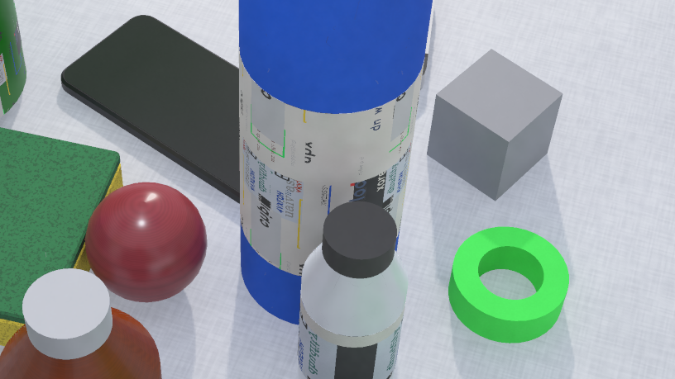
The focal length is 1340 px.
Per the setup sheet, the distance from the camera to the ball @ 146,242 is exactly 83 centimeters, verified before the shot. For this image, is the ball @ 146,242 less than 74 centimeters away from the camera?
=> no
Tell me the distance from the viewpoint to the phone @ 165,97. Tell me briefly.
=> It's 99 centimeters away.
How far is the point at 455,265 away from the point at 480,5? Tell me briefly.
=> It comes to 29 centimeters.
